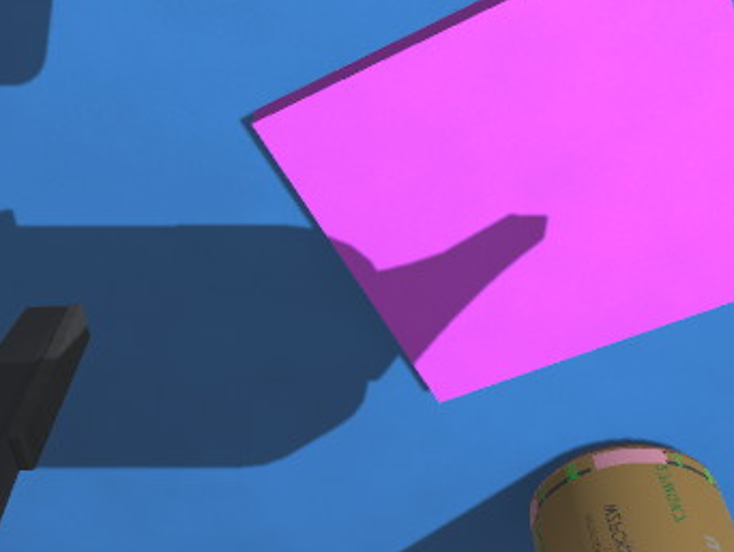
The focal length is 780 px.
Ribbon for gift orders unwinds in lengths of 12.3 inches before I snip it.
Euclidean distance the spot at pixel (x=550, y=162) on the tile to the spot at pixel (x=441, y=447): 3.8 inches
